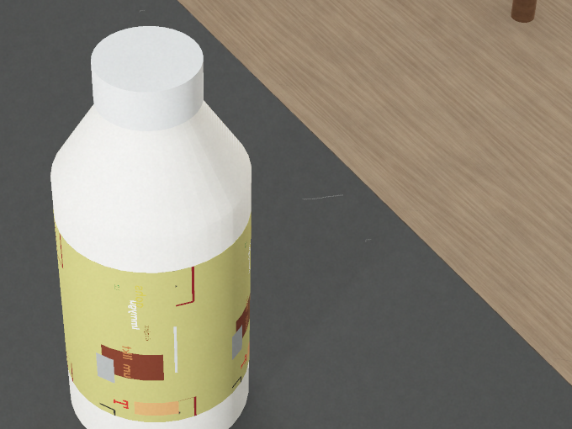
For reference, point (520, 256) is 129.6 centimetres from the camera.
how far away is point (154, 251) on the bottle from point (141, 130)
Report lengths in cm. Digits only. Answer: 2.7
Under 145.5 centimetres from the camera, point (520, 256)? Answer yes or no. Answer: Yes
